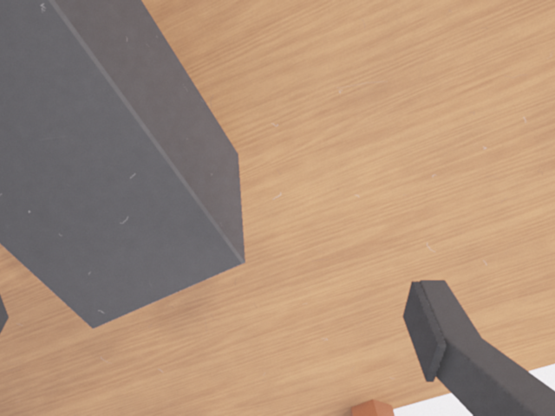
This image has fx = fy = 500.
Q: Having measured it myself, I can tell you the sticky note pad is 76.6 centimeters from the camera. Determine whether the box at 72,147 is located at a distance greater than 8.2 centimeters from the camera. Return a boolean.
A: True
